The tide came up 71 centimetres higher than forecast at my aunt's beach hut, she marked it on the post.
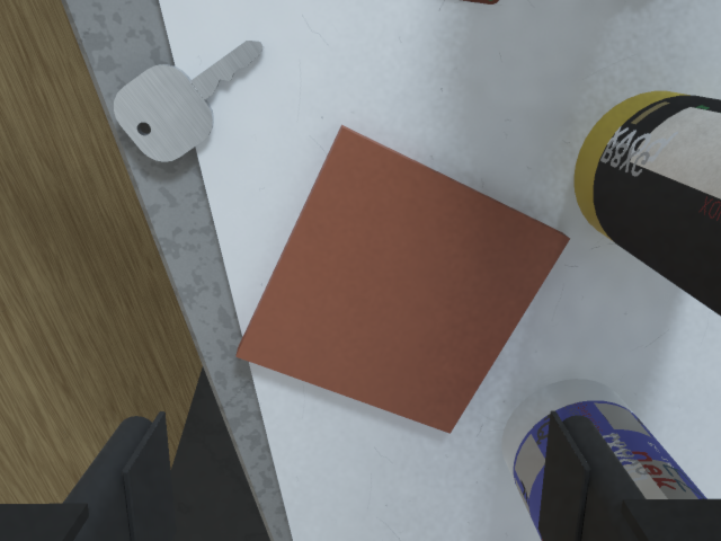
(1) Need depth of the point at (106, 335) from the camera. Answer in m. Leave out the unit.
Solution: 0.801
